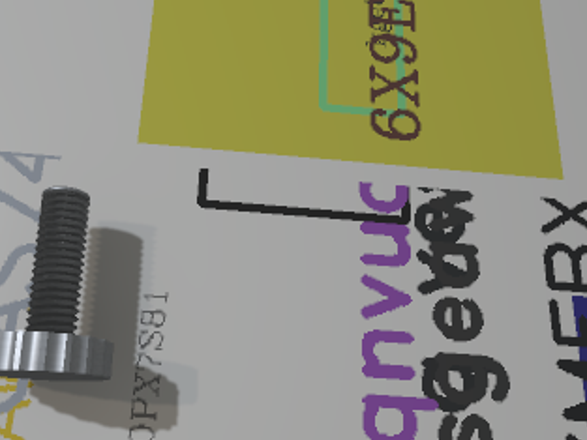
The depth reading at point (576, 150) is 25.1cm.
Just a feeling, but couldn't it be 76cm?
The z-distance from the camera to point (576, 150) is 25.1cm.
